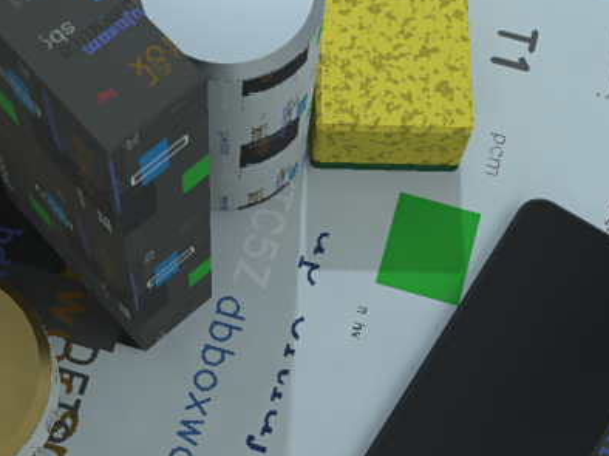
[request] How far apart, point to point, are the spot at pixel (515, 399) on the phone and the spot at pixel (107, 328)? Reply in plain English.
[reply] Straight line: 15.9 centimeters.
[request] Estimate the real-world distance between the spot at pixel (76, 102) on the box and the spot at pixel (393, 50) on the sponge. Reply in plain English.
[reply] The distance is about 20.6 centimeters.
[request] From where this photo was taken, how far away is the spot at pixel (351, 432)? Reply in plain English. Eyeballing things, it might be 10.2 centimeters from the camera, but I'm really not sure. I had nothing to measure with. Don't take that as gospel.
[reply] It's roughly 51.3 centimeters from the lens.
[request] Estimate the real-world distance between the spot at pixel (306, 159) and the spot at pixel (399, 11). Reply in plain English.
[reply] Straight line: 7.1 centimeters.
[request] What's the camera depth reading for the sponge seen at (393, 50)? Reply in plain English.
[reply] That's 52.9 centimeters.
